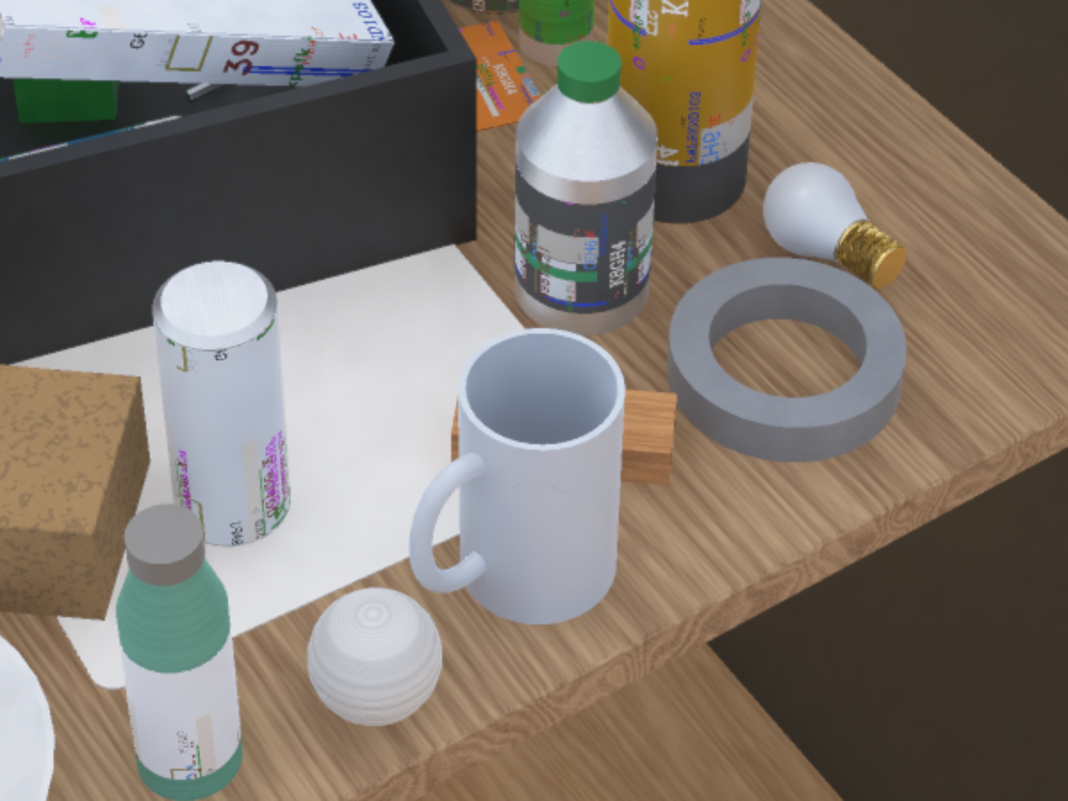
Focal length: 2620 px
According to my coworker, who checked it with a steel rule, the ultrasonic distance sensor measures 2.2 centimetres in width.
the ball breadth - 5.5 centimetres
